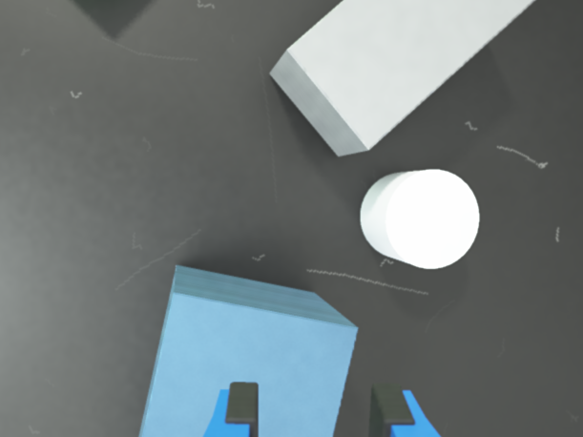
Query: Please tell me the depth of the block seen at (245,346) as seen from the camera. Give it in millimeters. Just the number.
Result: 169
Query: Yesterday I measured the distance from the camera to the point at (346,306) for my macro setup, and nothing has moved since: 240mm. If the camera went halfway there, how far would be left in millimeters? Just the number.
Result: 120
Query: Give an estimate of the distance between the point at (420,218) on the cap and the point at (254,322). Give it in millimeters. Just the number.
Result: 80
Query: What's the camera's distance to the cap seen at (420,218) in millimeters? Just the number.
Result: 211
